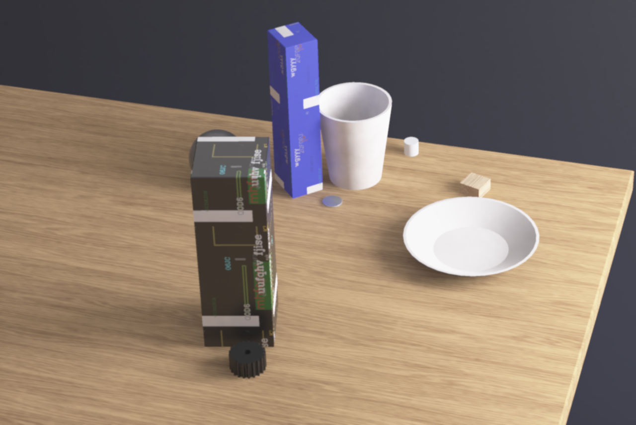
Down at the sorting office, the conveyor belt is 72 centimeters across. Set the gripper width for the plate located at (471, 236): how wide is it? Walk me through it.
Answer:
Distance ≈ 199.0 cm
Edge pixels: (403, 236), (538, 236)
Span in the image = 538 - 403 = 135 px
Focal length ≈ 1840 px
True span = distance · span in the image / focal length = 199.0 · 135 / 1840 = 14.6 cm
